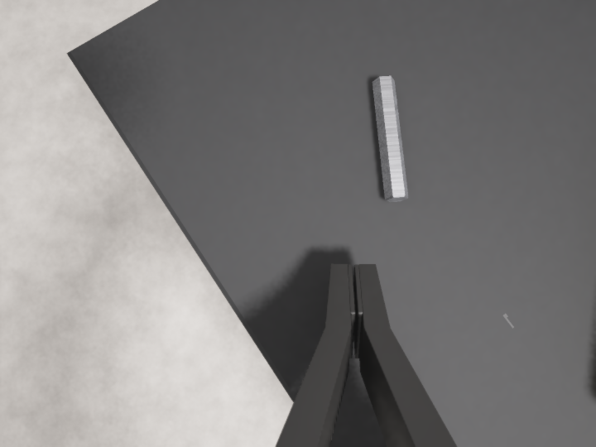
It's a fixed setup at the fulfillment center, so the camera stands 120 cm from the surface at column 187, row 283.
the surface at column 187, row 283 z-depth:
120 cm
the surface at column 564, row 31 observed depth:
22.3 cm
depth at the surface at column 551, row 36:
22.3 cm
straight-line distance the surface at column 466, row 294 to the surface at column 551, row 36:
13.7 cm
